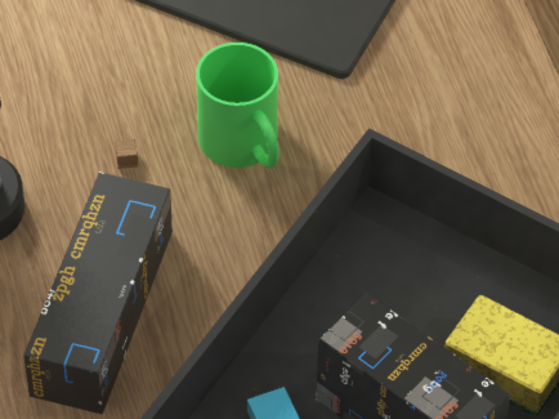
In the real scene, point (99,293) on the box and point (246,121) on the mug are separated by 0.2 m, point to point.
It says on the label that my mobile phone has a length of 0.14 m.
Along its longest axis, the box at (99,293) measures 0.2 m.
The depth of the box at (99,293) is 2.1 m.
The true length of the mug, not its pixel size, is 0.1 m.
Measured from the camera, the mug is 2.2 m away.
